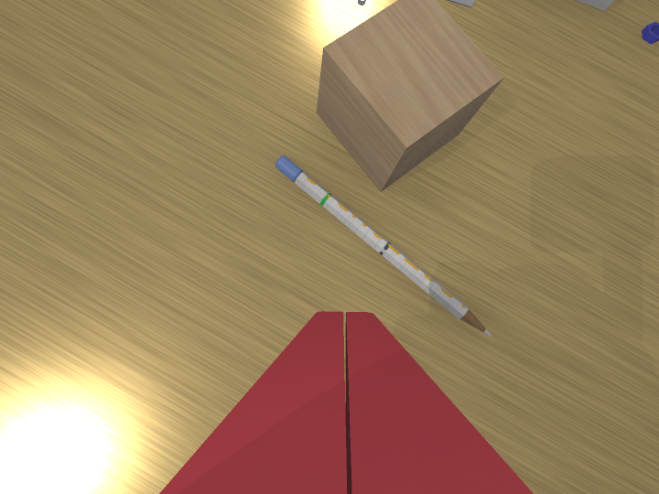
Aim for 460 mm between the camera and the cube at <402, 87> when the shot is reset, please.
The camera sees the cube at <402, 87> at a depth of 179 mm.
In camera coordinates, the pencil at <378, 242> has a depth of 213 mm.
